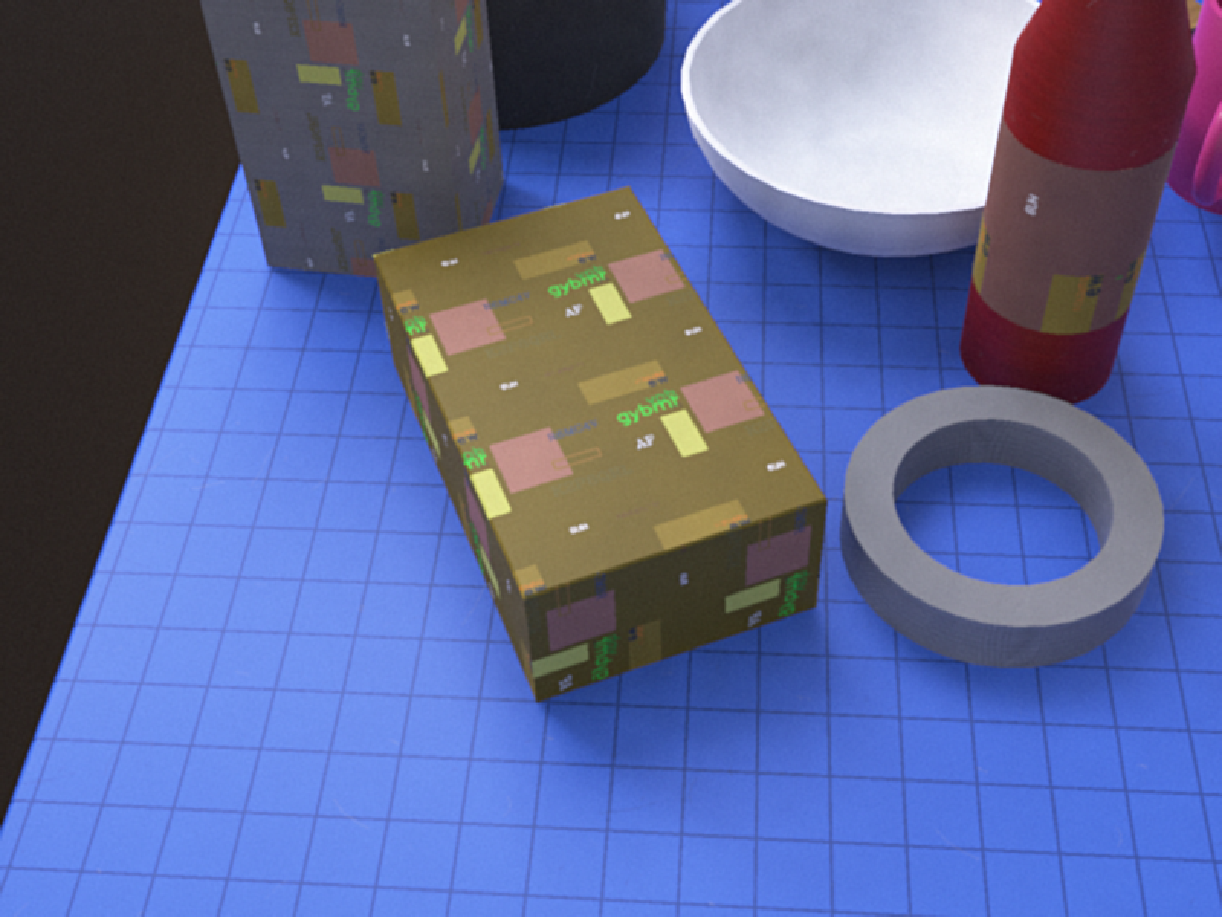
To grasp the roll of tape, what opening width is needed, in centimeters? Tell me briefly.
Maybe 10.7 cm.

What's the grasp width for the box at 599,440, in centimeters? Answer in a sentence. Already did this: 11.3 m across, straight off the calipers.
11.3 m can't be right. It looks like about 11.3 cm.

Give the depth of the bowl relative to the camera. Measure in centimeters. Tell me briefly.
Somewhere near 74 cm.

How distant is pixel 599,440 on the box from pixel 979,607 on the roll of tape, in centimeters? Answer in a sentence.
My estimate is 13.7 cm.

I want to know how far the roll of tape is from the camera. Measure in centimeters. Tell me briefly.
Around 53.1 cm.

